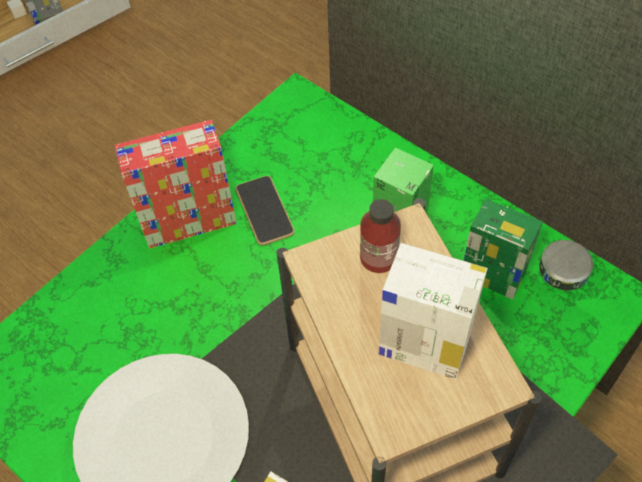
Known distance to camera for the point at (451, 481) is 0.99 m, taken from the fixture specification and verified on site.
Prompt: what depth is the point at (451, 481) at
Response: 0.99 m

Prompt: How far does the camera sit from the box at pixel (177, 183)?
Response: 1.105 m

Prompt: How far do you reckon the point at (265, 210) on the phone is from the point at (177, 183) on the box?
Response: 0.164 m

